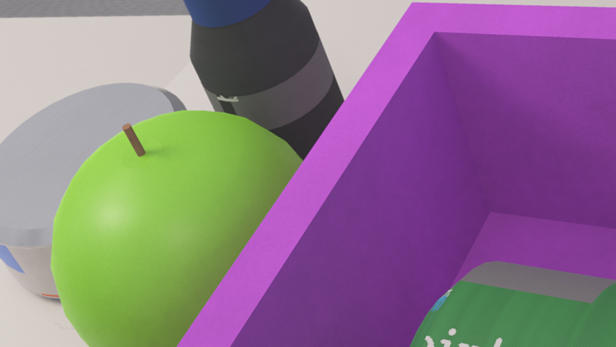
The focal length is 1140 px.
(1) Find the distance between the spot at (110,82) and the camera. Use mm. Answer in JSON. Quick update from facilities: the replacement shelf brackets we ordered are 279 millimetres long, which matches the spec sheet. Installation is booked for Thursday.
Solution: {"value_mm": 511}
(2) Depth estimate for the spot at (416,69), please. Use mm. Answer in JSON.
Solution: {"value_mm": 313}
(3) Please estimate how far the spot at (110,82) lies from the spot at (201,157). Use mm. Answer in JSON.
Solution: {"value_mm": 211}
